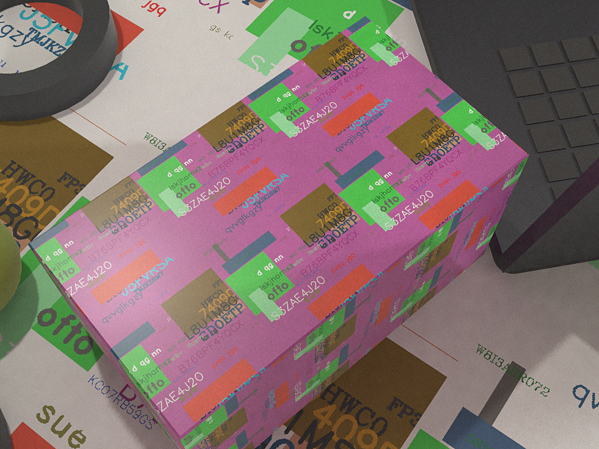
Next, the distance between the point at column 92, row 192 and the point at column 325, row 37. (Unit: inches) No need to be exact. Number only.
7
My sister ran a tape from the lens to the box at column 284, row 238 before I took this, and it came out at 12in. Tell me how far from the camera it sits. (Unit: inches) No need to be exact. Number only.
12
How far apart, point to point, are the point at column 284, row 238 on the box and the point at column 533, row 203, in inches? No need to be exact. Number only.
6
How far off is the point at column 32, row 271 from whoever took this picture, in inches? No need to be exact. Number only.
16
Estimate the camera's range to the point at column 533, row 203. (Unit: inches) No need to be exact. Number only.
16
